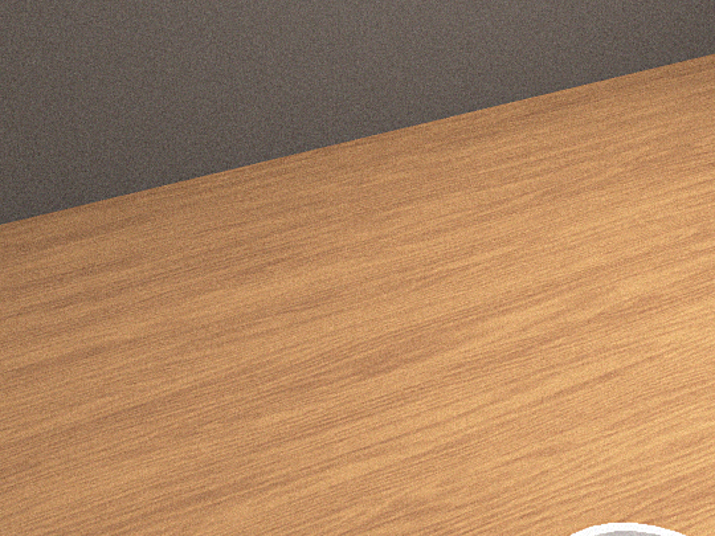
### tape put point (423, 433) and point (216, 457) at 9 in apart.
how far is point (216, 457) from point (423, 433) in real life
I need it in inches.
That's given as 9 in.

